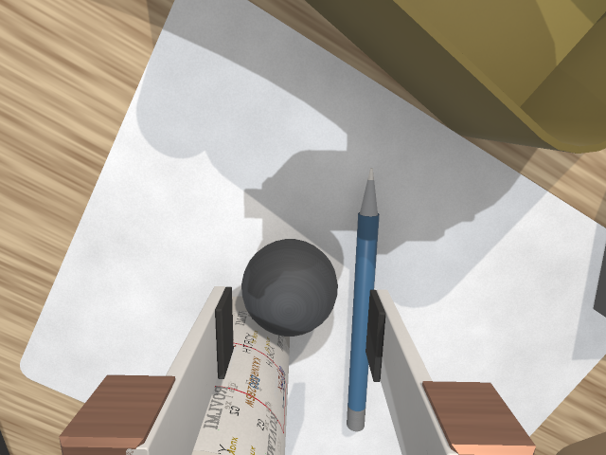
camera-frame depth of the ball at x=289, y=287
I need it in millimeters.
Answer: 152
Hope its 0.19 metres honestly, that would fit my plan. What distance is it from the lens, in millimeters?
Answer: 152
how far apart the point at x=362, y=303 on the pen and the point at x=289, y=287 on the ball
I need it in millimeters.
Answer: 52
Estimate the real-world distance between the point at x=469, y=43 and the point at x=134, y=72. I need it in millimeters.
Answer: 144
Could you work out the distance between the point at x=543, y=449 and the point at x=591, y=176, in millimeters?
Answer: 164
